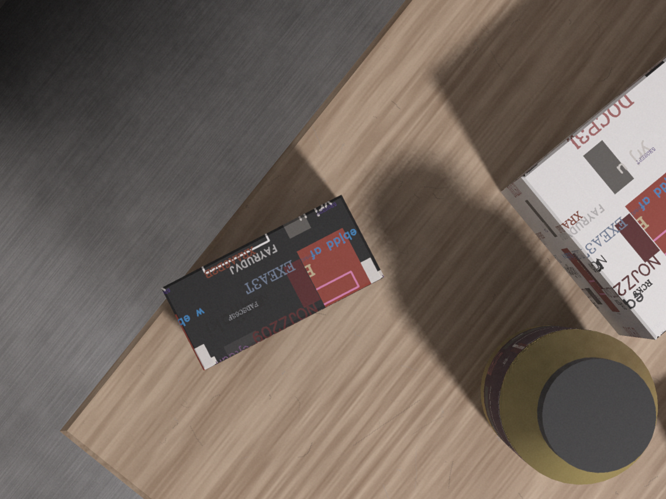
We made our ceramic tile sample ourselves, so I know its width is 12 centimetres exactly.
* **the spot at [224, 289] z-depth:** 53.3 centimetres.
